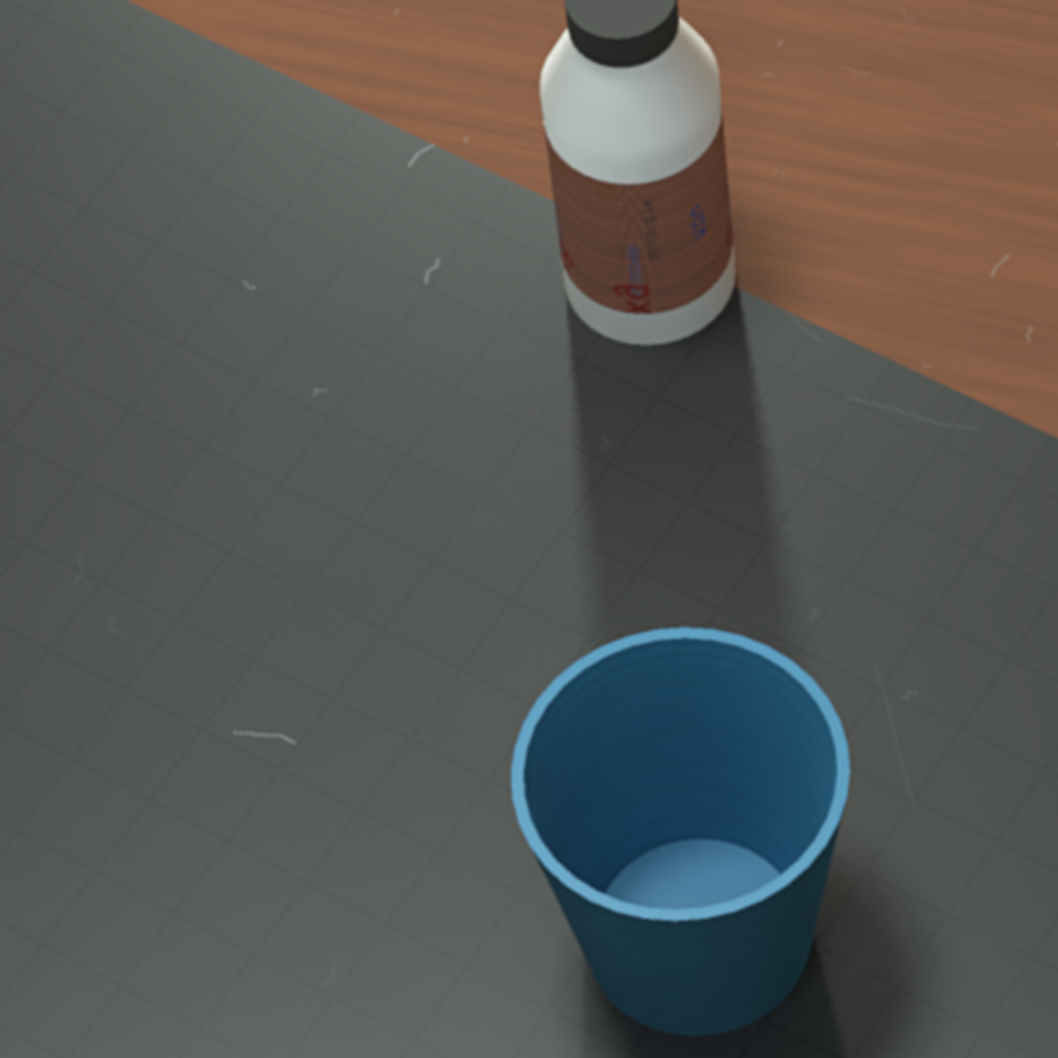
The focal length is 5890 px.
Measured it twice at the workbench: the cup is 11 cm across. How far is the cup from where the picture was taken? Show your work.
Actual size = 11.0 cm (your figure)
Edge pixels: (555, 894), (846, 751)
Size in pixels = sqrt((846 - 555)^2 + (894 - 751)^2) = 324 px
Depth = focal length * actual size / size in pixels = 5890 * 11.0 / 324 = 200.0 cm
